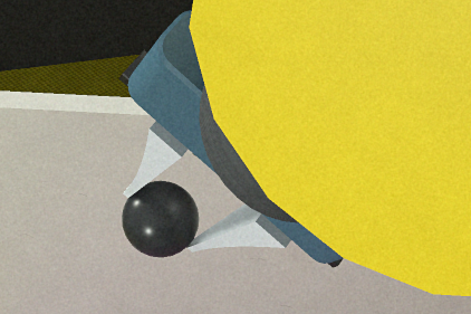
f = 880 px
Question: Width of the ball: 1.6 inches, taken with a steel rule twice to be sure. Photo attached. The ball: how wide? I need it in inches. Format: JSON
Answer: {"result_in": 1.6}

